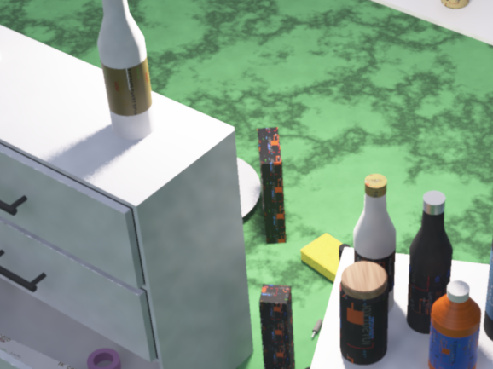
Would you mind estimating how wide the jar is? 0.06 m
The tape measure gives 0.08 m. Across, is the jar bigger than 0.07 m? Yes
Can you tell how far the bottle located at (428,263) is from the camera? 1.98 m
